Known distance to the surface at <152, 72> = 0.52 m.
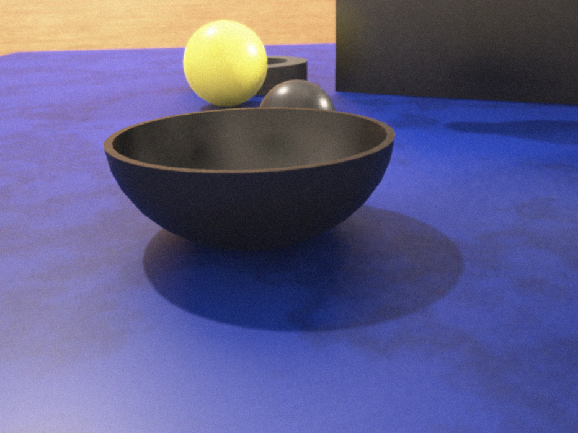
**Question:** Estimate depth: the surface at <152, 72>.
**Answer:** In camera coordinates, the surface at <152, 72> has a depth of 0.52 m.

